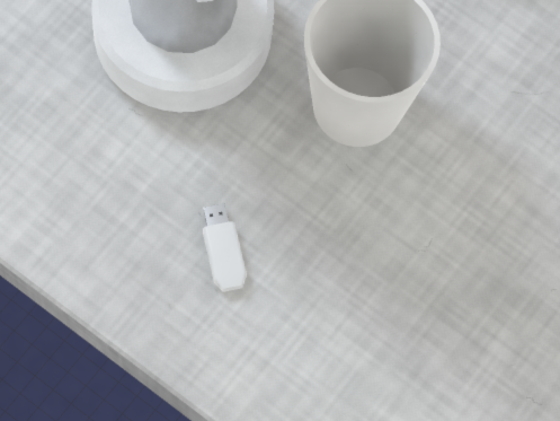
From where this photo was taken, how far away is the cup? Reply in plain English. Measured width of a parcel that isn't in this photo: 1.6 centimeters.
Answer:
About 103.9 centimeters.
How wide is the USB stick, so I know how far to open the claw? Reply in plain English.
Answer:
Roughly 1.8 centimeters.
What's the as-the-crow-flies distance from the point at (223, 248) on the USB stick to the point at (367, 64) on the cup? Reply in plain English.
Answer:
Just about 13.7 centimeters.
